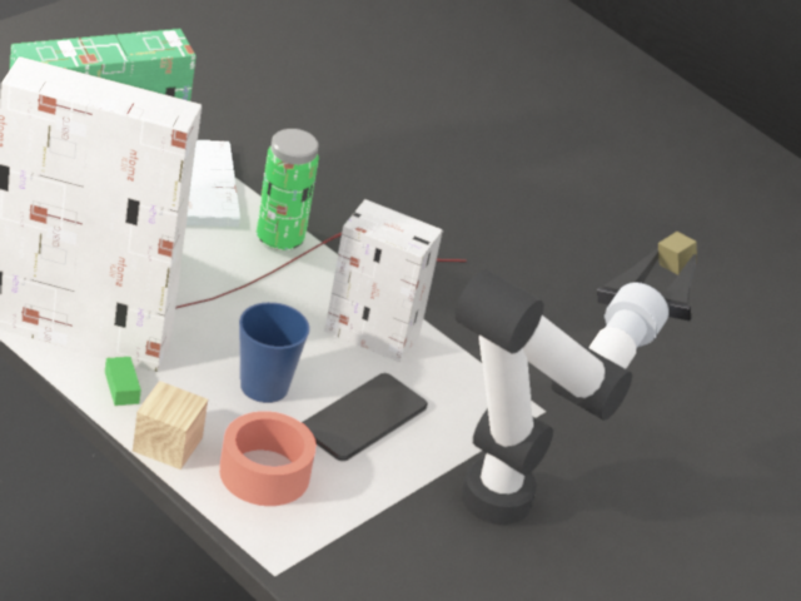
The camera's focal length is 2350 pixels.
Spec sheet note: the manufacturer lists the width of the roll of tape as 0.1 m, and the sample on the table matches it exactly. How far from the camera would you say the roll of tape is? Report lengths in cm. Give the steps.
Real size = 10.0 cm, as given
Endpoints: (221, 451), (312, 465)
Size in the image = √((312 − 221)² + (465 − 451)²) = 92 px
Distance from the camera = focal length × real size ÷ size in the image = 2350 × 10.0 ÷ 92 = 255.4 cm
